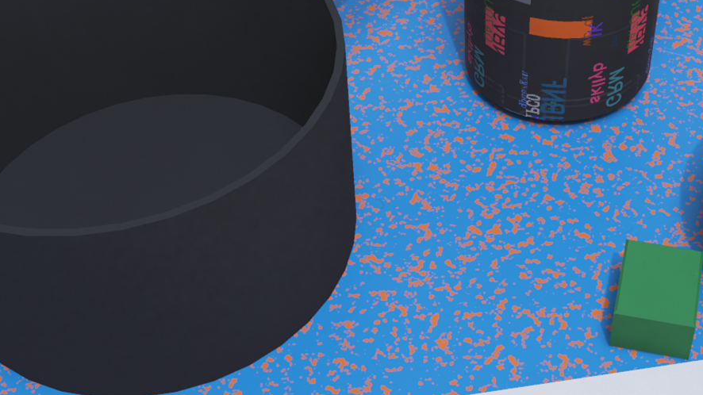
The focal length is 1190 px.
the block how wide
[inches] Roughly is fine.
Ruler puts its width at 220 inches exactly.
Roughly 1 inch. The 220 inches figure must have the wrong number or unit.

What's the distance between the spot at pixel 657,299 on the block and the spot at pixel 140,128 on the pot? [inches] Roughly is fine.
10 inches

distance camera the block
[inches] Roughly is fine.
17 inches

